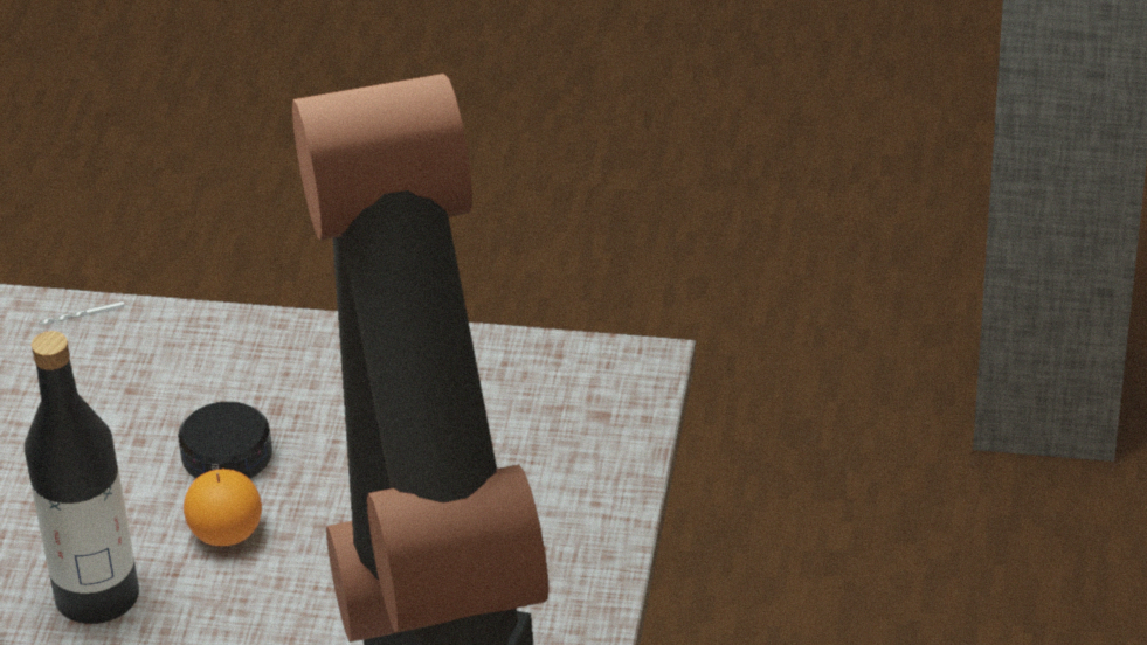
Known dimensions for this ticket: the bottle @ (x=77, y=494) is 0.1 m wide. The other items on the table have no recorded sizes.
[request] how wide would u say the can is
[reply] Approx. 0.11 m.
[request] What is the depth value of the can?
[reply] Approx. 4.17 m.
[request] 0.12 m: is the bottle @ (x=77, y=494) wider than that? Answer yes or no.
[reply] No.
